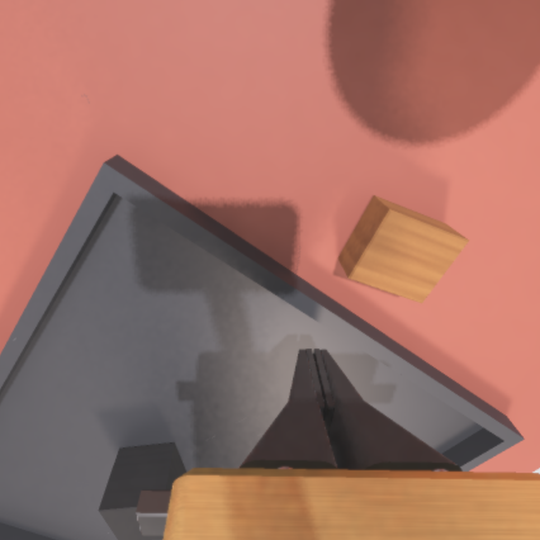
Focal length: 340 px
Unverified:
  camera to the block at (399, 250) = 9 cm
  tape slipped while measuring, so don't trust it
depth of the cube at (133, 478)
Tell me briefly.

The distance between the lens and the cube at (133, 478) is 17.4 cm.

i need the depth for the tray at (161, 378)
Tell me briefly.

The tray at (161, 378) is at a depth of 16.5 cm.

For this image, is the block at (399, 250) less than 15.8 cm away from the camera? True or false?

true

